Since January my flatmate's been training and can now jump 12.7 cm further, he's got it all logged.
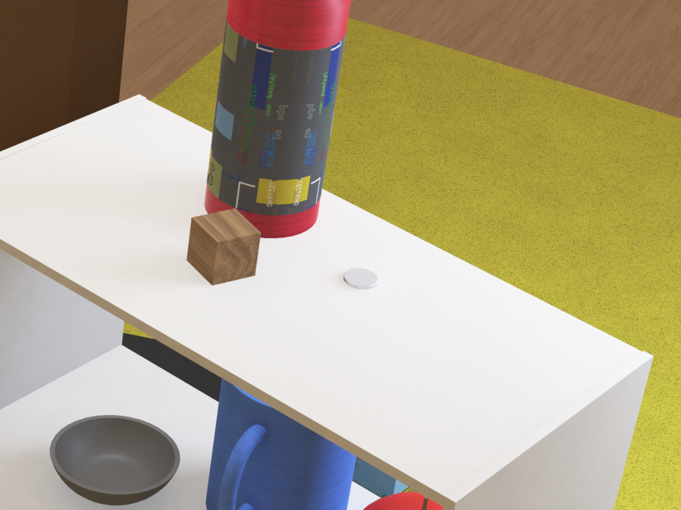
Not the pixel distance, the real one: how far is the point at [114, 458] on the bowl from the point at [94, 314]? 11.4 cm
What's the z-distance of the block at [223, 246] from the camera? 109.1 cm
